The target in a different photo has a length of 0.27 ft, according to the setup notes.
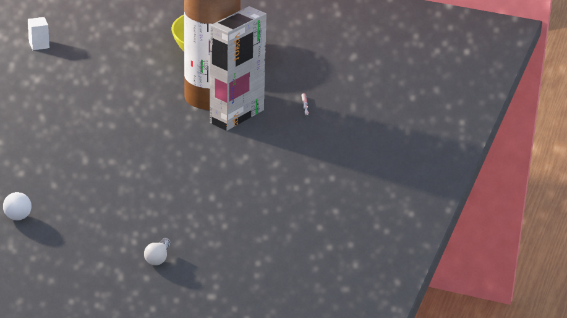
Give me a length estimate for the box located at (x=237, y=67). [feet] 0.6
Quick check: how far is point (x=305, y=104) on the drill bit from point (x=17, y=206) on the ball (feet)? 1.8
